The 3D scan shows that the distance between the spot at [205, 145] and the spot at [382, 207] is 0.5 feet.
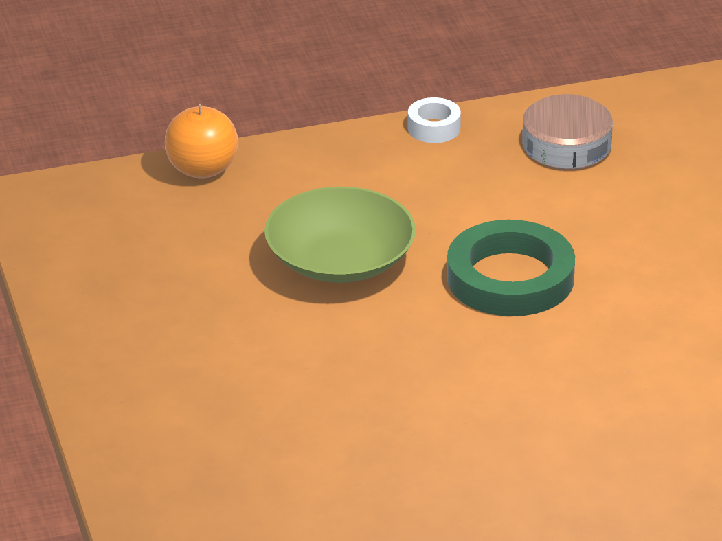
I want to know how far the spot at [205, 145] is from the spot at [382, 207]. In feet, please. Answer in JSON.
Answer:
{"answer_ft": 0.5}
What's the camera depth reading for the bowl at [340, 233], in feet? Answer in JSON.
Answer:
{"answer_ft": 8.1}
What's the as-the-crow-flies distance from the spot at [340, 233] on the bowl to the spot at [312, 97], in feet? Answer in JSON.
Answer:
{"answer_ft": 4.7}
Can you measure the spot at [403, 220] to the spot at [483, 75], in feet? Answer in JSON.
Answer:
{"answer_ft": 4.9}
